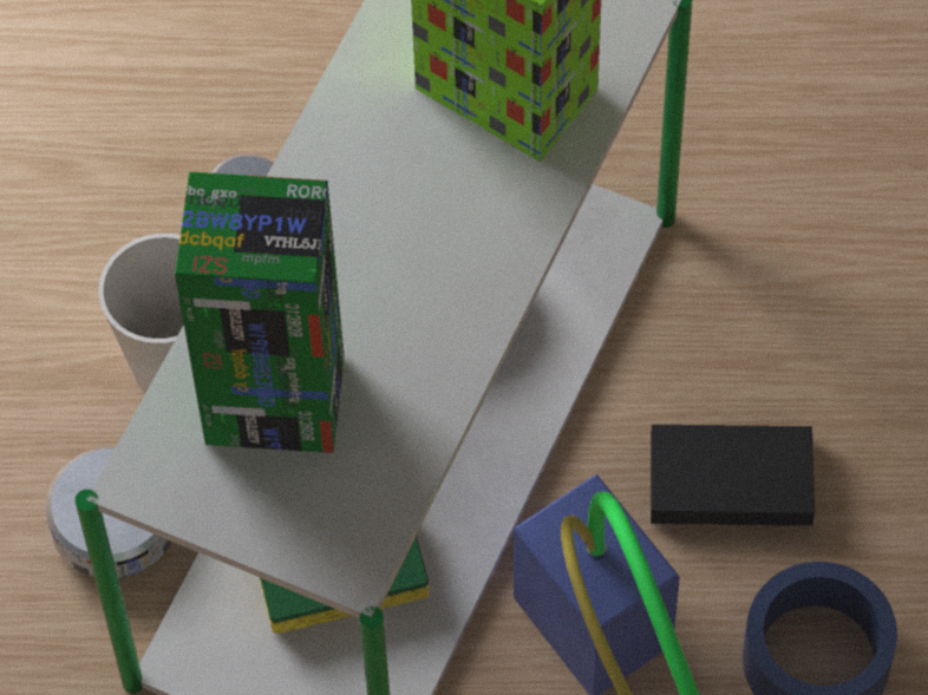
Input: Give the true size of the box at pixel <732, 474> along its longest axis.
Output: I'd put the box at pixel <732, 474> at 0.11 metres.
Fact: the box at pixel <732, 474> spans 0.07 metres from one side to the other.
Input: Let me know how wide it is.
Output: It's 0.07 metres.
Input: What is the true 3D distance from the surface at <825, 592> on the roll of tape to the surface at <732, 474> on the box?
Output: 0.11 metres
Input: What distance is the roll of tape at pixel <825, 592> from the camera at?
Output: The camera is 2.33 metres from the roll of tape at pixel <825, 592>.
